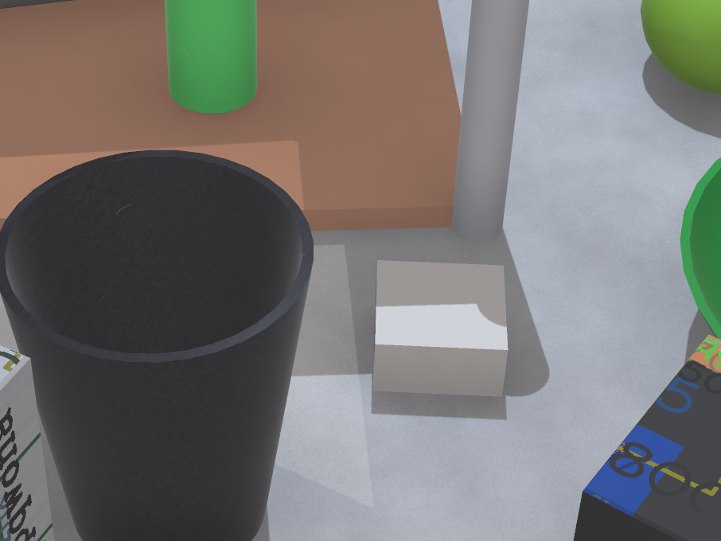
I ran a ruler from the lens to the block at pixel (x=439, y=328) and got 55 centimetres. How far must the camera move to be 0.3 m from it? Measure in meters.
0.25 m.
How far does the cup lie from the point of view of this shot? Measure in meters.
0.511 m.
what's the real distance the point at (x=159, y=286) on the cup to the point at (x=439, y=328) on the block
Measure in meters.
0.094 m.
